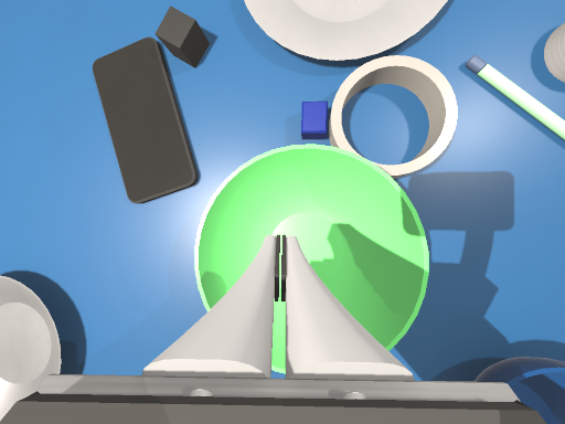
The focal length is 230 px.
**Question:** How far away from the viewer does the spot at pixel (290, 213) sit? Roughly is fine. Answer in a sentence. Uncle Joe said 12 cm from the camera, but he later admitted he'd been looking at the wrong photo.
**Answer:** The distance between the lens and the spot at pixel (290, 213) is 20 cm.

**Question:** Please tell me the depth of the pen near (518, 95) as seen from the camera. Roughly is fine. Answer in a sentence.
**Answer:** Measured from the camera, the pen near (518, 95) is 18 cm away.

